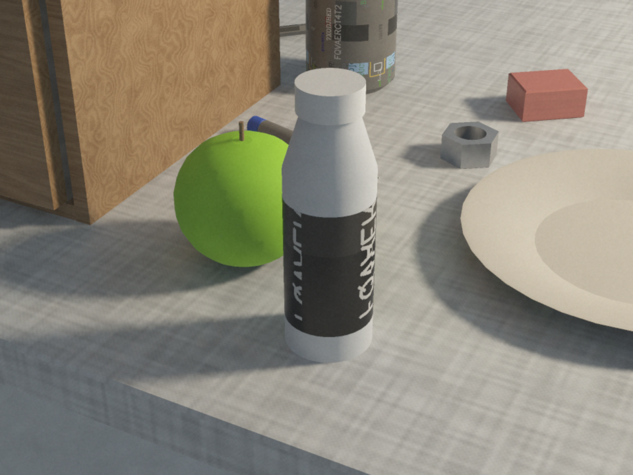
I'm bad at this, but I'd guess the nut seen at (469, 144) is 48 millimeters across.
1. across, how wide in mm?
35
